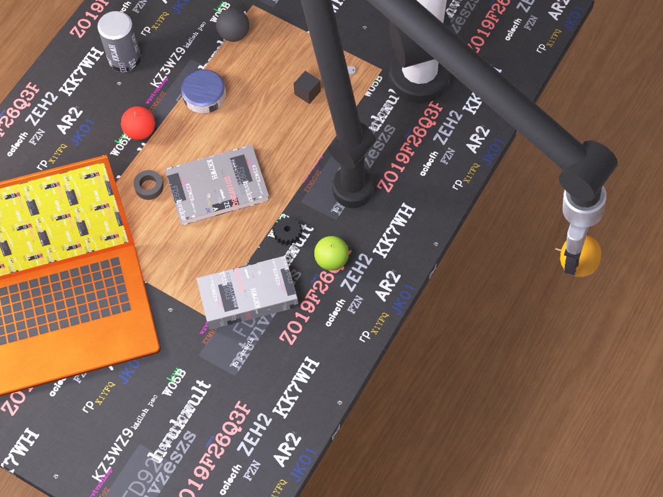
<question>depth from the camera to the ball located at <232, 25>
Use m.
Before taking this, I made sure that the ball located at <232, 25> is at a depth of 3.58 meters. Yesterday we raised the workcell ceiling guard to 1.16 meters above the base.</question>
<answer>3.58 meters</answer>
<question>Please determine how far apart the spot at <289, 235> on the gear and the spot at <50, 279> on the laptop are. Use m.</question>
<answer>0.62 meters</answer>
